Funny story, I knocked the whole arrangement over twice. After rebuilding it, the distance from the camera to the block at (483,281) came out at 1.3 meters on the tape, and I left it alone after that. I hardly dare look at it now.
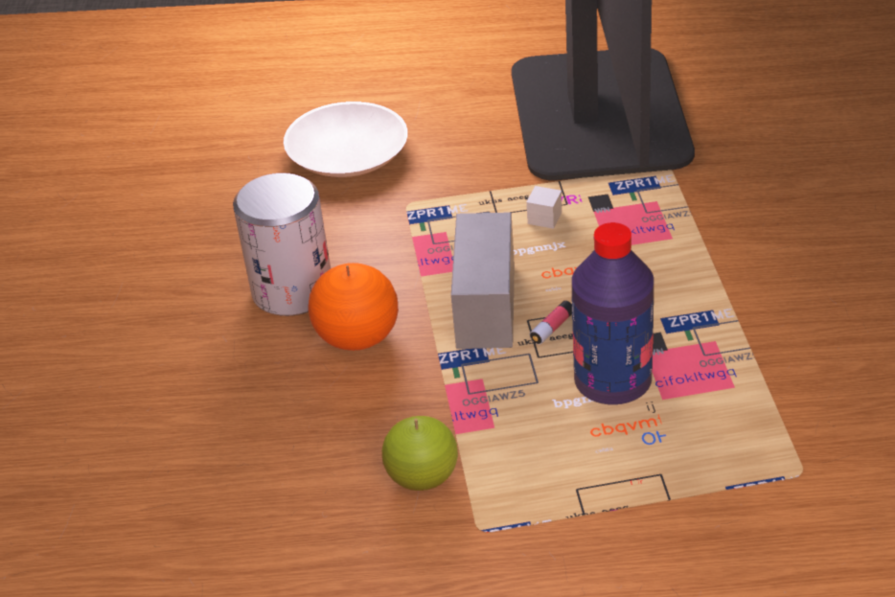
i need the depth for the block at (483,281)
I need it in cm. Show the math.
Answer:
Distance from the camera ~ 130.0 cm, as given
So the depth is 130.0 cm.
